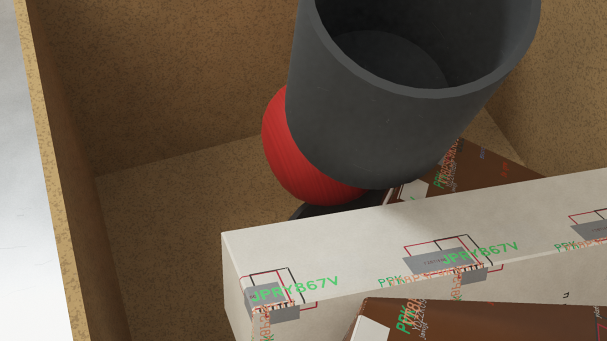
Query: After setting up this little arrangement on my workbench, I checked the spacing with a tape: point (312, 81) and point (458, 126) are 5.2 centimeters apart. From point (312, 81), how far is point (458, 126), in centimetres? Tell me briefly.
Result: The segment joining point (312, 81) and point (458, 126) has a length of 5.2 centimeters.
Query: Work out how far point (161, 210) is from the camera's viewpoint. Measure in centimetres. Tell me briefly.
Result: The distance between the lens and point (161, 210) is 44.8 centimeters.
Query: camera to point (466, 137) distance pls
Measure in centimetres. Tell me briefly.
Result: The distance from the camera to point (466, 137) is 48.5 centimeters.
